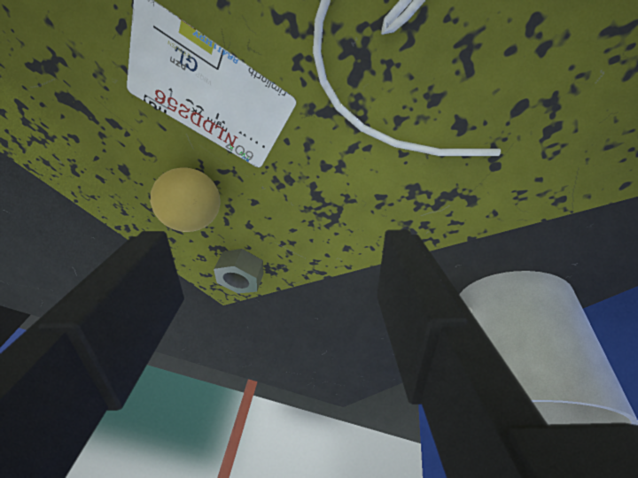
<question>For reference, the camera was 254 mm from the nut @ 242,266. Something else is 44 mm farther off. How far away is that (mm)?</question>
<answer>298 mm</answer>
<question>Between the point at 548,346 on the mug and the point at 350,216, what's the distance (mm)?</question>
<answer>Roughly 151 mm</answer>
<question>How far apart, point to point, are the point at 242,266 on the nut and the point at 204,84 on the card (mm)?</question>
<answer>Roughly 143 mm</answer>
